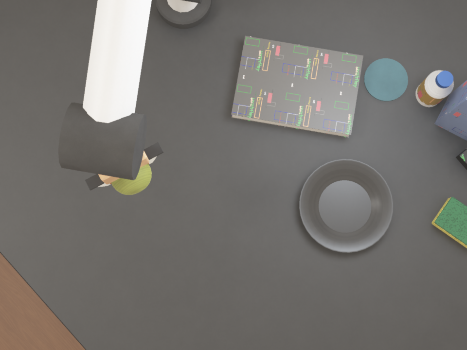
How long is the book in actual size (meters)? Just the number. 0.23
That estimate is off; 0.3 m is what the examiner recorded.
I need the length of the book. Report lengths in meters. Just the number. 0.3
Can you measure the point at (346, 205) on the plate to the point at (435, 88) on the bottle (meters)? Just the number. 0.36
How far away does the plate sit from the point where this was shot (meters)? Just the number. 1.91
